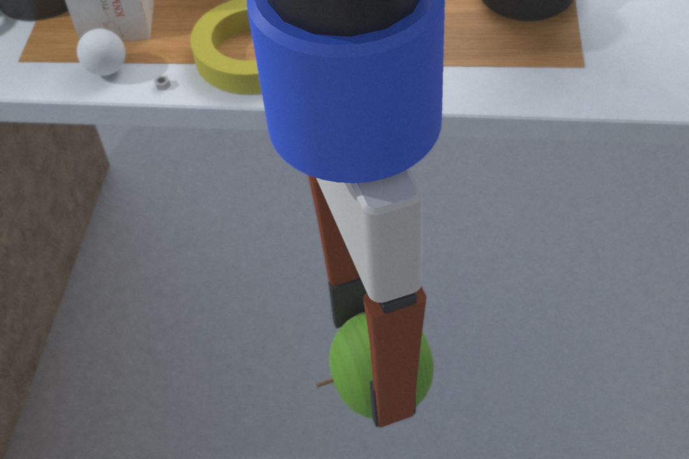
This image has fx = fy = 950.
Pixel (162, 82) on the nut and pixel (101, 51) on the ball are 6 centimetres apart.
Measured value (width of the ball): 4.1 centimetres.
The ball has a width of 4.1 centimetres.
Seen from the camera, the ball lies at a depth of 85.3 centimetres.
